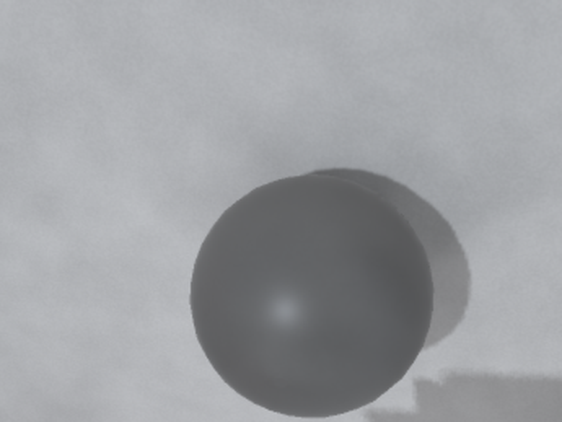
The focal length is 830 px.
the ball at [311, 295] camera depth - 6.6 in.
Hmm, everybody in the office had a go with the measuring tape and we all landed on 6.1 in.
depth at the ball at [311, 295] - 6.1 in.
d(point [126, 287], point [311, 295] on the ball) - 3.6 in.
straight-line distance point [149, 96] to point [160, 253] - 1.8 in.
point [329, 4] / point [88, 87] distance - 2.4 in.
